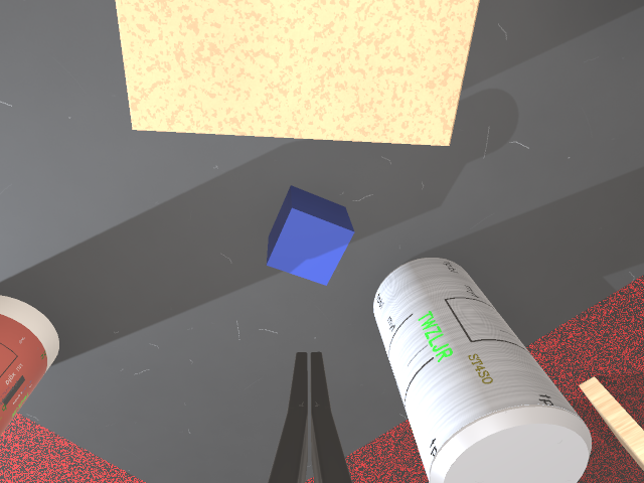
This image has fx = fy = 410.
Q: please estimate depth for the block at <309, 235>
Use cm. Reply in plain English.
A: That's 20cm.
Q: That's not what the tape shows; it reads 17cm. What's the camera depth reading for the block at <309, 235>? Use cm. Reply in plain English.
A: Depth: 17cm.
